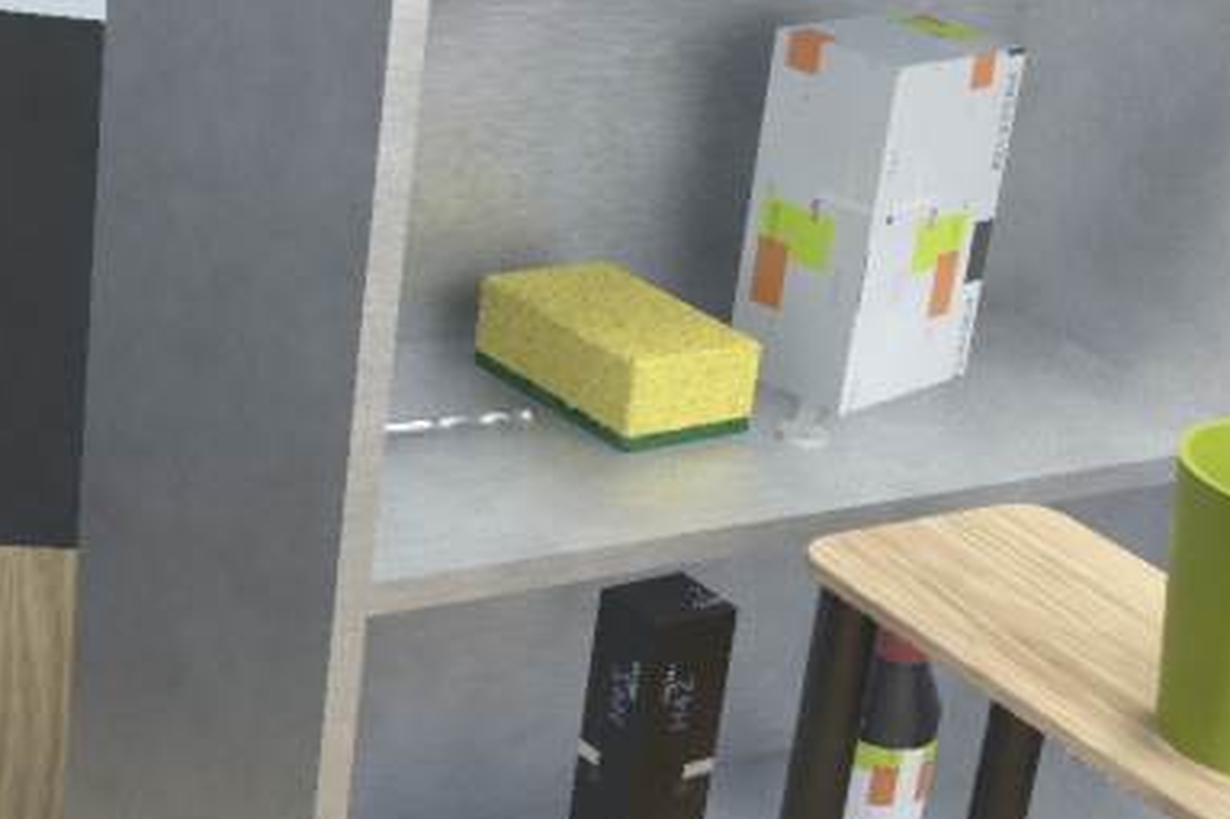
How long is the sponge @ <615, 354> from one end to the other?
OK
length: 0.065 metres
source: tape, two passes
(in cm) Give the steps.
Real size = 6.5 cm (from the question)
So the length is 6.5 cm.
